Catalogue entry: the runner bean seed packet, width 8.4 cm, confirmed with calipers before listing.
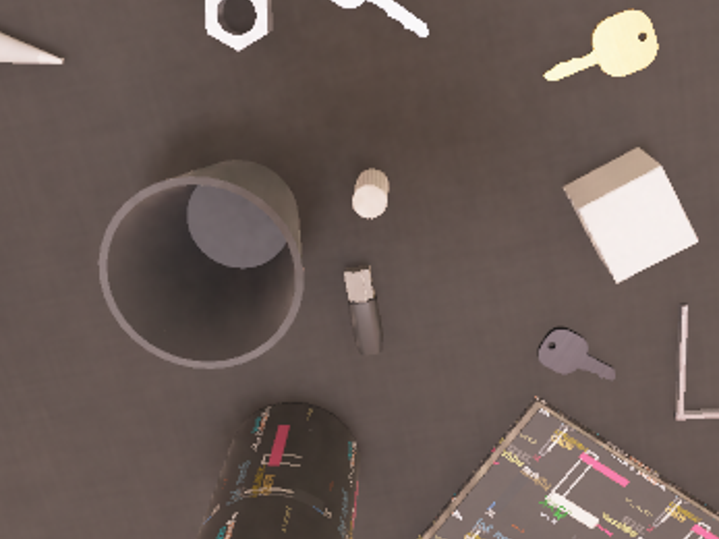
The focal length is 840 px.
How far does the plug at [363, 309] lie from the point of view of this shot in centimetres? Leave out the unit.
39.4
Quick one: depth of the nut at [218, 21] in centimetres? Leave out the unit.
35.2
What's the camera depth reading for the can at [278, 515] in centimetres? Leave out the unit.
33.8
